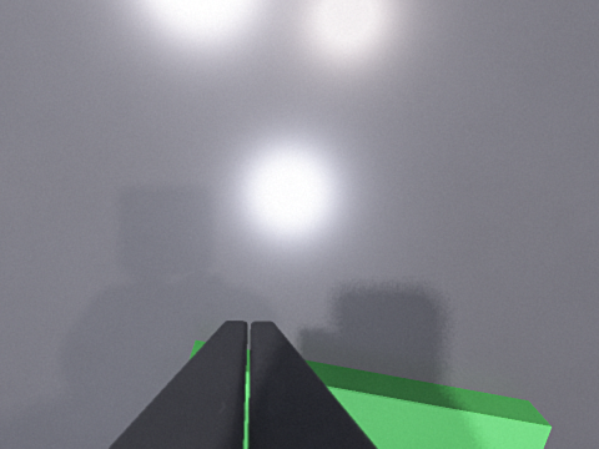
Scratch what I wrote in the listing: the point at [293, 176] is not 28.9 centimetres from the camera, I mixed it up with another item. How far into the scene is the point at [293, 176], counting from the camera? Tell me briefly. Roughly 25.9 centimetres.
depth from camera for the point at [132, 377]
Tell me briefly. Maybe 28.1 centimetres.
